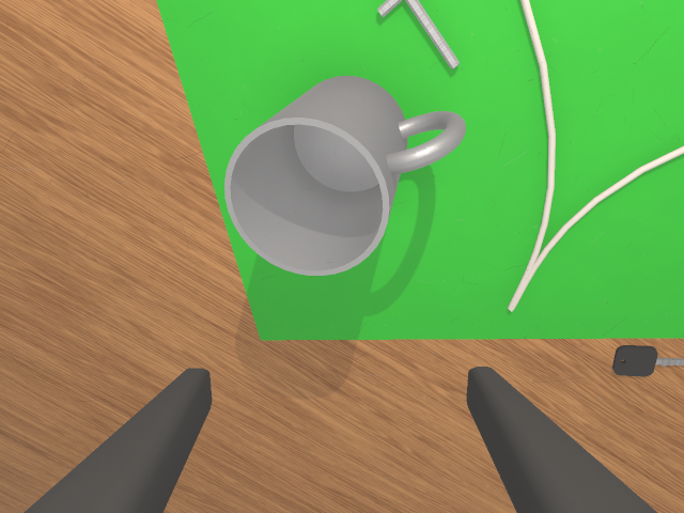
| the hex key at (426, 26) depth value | 26.8 cm |
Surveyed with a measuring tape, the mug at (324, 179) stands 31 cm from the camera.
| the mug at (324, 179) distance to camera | 31 cm |
